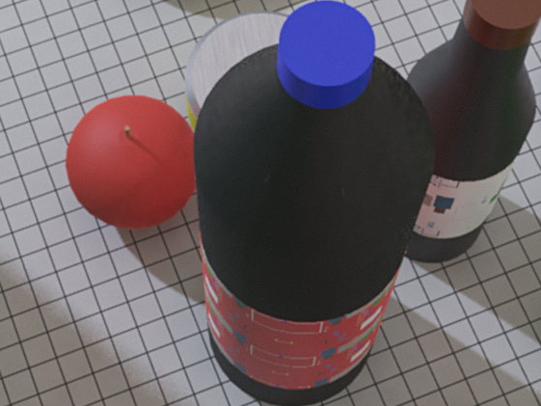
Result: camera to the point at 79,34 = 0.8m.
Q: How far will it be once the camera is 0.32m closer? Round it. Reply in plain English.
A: It works out to 0.48m.
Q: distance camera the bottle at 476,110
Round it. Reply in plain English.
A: The bottle at 476,110 has a depth from the camera of 0.59m.
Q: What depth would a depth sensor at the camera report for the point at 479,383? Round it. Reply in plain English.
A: Relative to the camera, the point at 479,383 sits at a depth of 0.73m.
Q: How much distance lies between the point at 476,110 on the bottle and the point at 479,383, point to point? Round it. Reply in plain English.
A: The 3D distance between the point at 476,110 on the bottle and the point at 479,383 comes to 0.2m.
